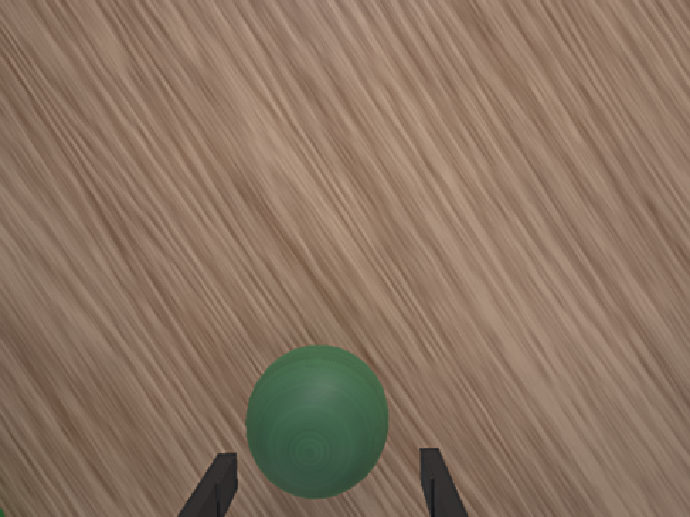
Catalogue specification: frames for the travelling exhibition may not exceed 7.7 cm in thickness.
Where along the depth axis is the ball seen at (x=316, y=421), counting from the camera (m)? 0.156
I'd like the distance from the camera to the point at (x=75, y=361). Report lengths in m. 0.226
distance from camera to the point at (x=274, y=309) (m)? 0.221
